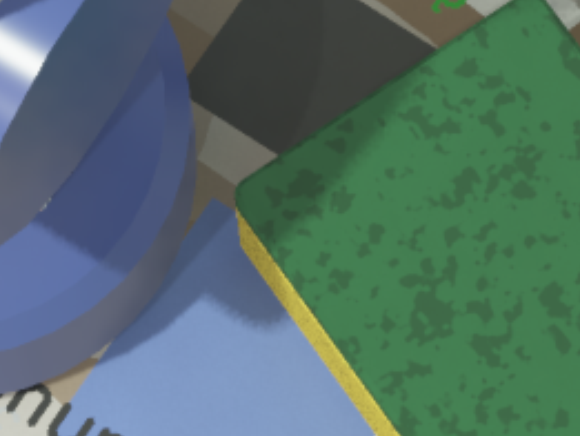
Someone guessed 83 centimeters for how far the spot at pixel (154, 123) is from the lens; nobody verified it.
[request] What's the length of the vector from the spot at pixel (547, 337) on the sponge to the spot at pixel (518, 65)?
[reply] 4.7 centimeters.
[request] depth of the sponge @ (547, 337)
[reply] 104.5 centimeters.
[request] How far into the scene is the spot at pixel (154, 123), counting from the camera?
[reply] 105.3 centimeters.
